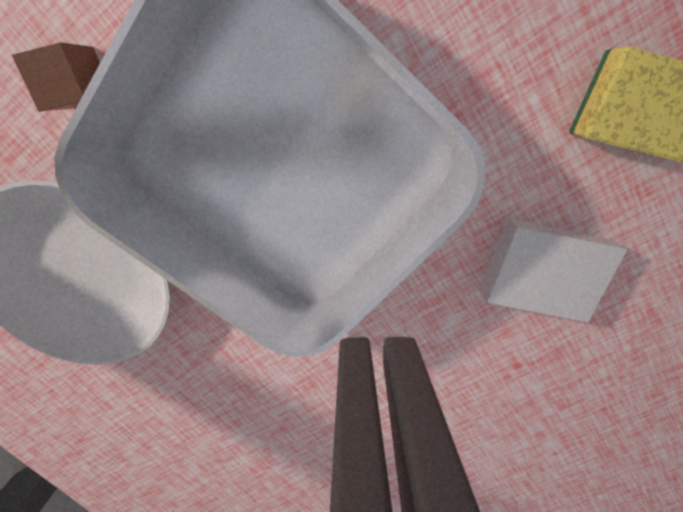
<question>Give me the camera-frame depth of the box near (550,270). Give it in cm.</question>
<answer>30.8</answer>
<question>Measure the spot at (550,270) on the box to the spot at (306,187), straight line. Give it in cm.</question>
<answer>20</answer>
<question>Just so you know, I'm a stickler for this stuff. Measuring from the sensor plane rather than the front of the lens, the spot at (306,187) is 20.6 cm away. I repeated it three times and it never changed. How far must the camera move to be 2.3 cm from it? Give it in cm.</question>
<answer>18.3</answer>
